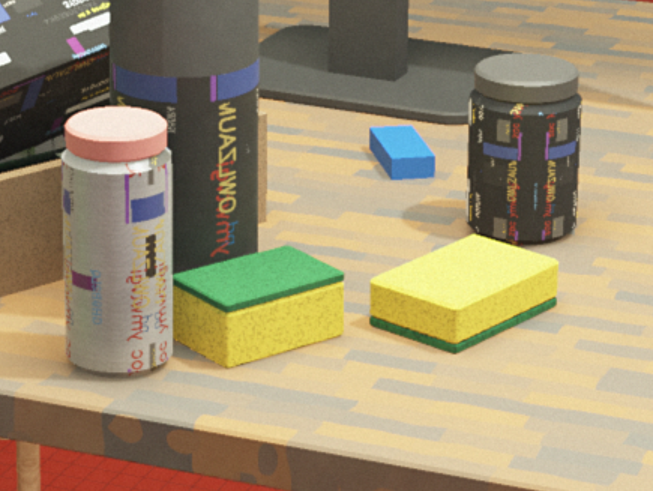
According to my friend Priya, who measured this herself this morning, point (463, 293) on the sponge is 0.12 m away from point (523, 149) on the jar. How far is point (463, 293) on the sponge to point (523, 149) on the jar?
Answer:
0.12 m
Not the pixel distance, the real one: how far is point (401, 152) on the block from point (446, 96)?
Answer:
0.11 m
